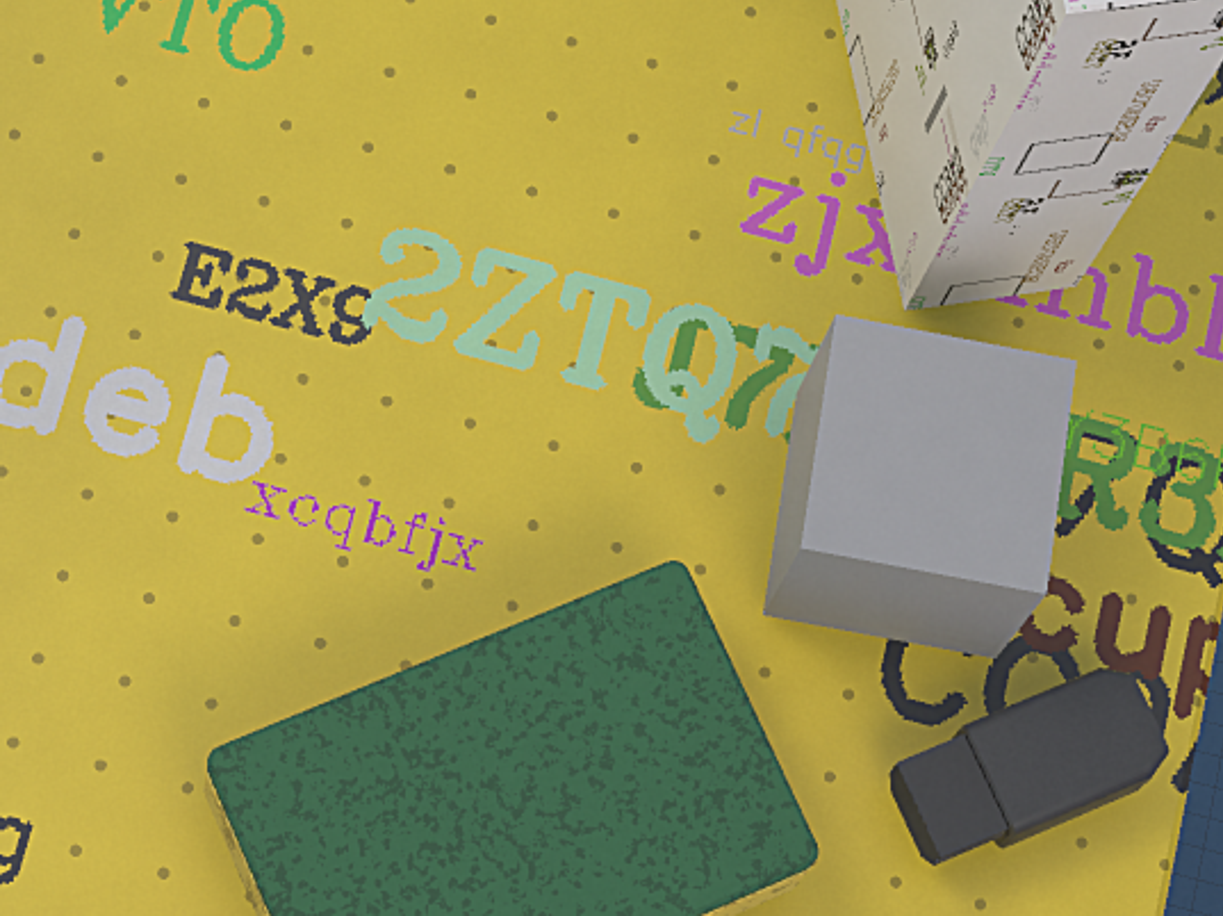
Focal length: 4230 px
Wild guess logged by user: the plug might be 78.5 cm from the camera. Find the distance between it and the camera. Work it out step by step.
Physical span ~ 2.5 cm
Endpoints: (1004, 710), (1053, 825)
Span in pixels = sqrt((1053 - 1004)**2 + (825 - 710)**2) = 125 px
Distance from the camera = focal length * physical span / span in pixels = 4230 * 2.5 / 125 = 84.6 cm
